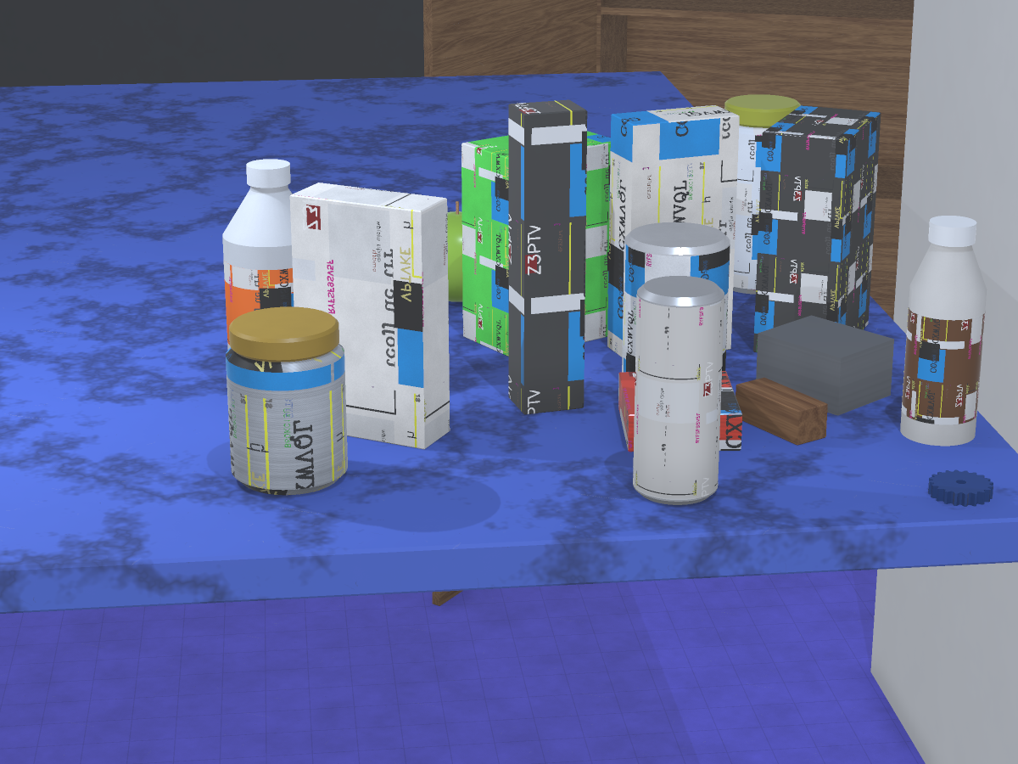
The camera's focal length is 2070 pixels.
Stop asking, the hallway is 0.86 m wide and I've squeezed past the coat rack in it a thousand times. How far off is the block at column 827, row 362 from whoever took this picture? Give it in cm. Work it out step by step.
Real span ≈ 9.7 cm
Endpoints: (757, 346), (891, 384)
Span in the image = √((891 − 757)² + (384 − 346)²) = 139 px
Depth = focal length × real span / span in the image = 2070 × 9.7 / 139 = 144.5 cm
